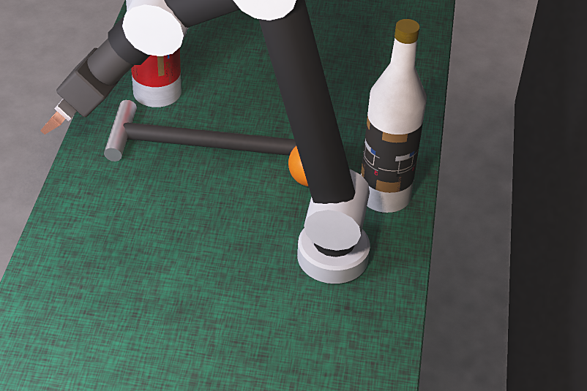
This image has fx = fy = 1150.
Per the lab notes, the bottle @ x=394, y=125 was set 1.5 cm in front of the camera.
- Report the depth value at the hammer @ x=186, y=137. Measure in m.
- 1.72 m
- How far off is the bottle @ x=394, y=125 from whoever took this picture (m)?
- I think there's been a mix-up: it looks like 1.54 m, not 1.5 cm.
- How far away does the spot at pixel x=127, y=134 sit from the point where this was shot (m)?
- 1.72 m
